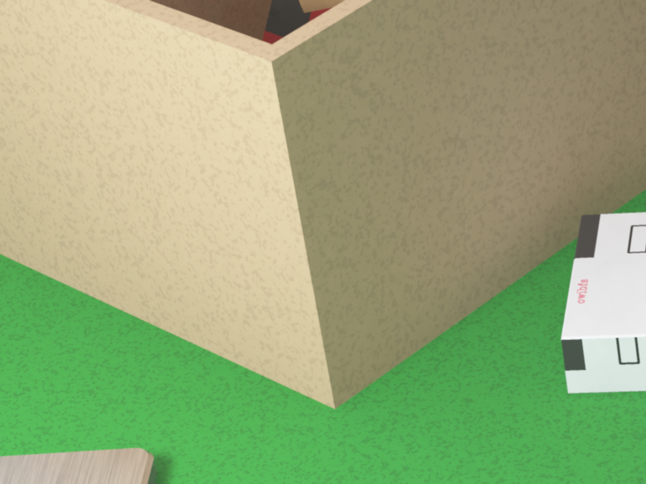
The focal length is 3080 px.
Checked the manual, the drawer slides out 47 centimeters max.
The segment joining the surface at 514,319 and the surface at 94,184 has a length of 19 centimeters.
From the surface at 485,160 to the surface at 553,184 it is 5 centimeters.
